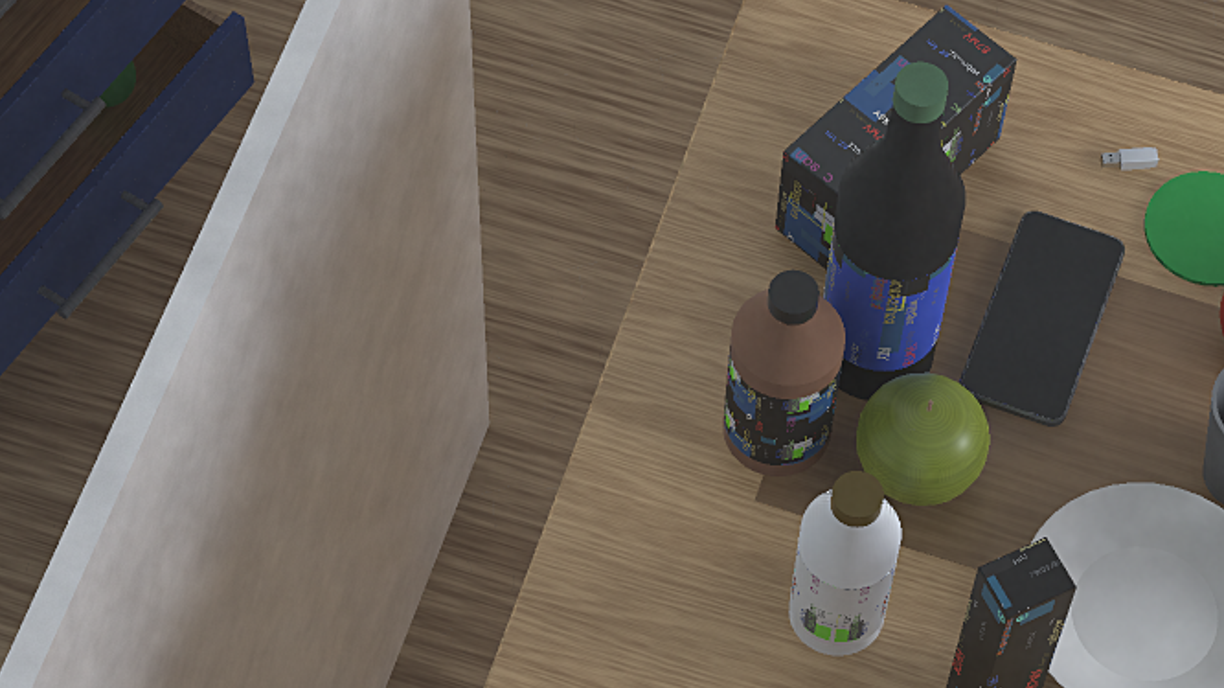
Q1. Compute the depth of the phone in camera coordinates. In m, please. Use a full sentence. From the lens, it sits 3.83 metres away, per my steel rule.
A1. The phone sits 3.83 metres from the camera.

